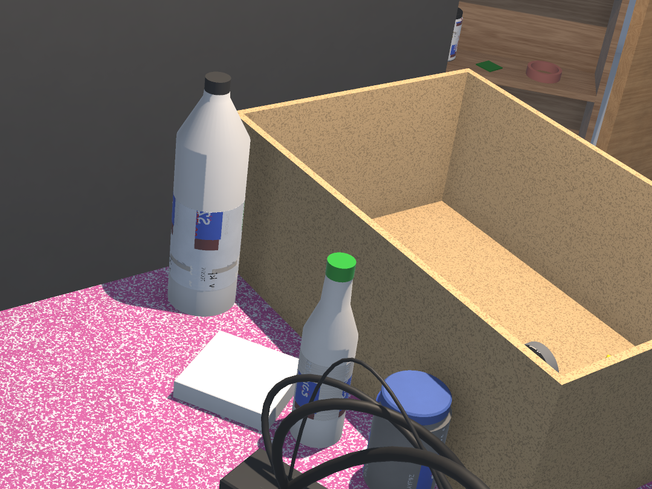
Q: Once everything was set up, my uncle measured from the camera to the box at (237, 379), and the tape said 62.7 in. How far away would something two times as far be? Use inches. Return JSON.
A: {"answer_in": 125.4}
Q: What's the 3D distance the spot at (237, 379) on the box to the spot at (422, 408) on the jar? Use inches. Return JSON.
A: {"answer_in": 12.2}
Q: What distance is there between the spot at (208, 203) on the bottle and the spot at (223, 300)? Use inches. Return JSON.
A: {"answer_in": 7.1}
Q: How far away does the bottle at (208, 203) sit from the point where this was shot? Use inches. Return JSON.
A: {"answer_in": 65}
